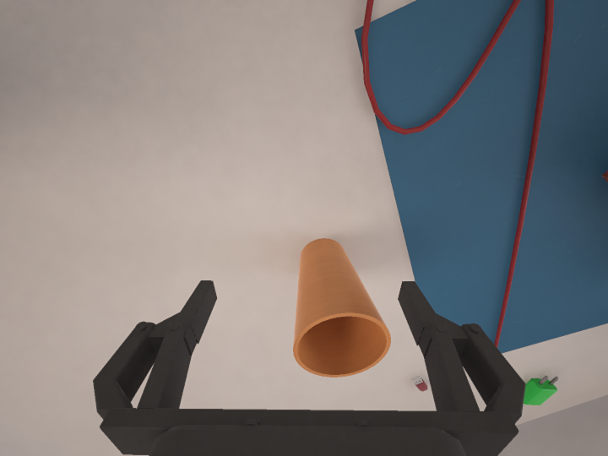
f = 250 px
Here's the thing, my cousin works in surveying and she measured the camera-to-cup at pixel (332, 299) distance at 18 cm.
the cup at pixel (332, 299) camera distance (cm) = 18
